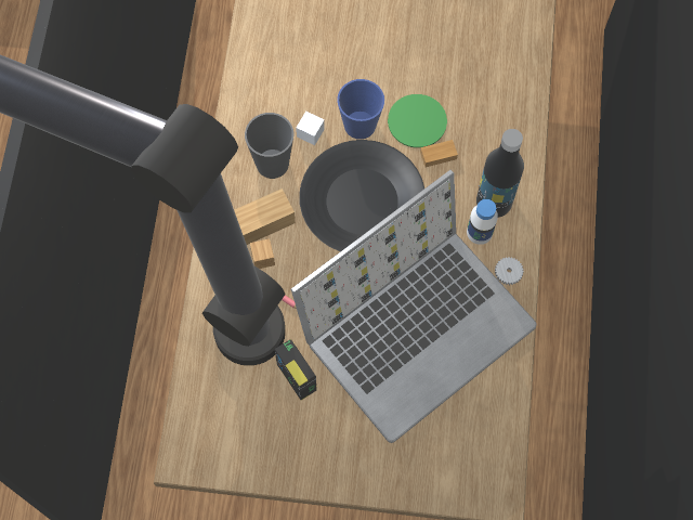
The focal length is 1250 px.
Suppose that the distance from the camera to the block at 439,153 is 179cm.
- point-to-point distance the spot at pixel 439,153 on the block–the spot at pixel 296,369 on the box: 40cm.
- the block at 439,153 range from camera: 179cm.
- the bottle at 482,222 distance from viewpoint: 169cm.
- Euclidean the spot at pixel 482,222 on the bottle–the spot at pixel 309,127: 29cm.
